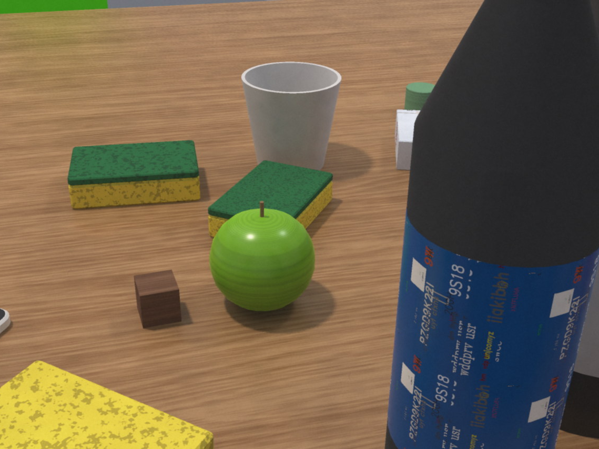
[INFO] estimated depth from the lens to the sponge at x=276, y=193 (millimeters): 599
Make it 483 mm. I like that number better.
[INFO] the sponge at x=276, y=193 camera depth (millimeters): 599
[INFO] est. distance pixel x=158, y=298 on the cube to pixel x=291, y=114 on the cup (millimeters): 231
